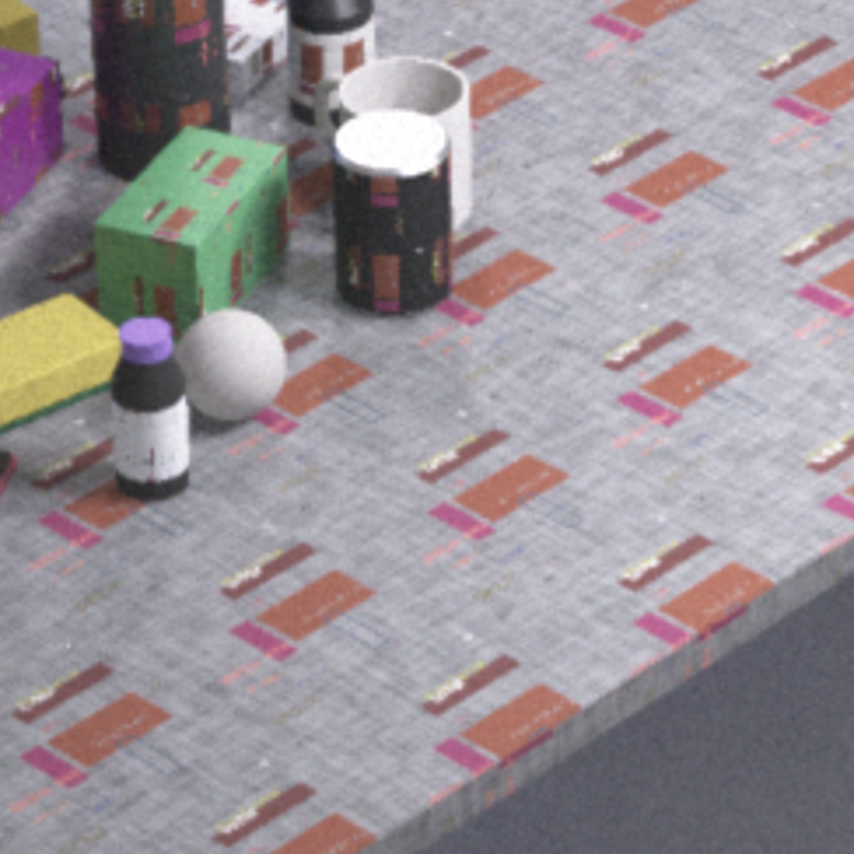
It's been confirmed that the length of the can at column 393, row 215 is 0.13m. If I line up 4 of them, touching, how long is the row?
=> 0.52m
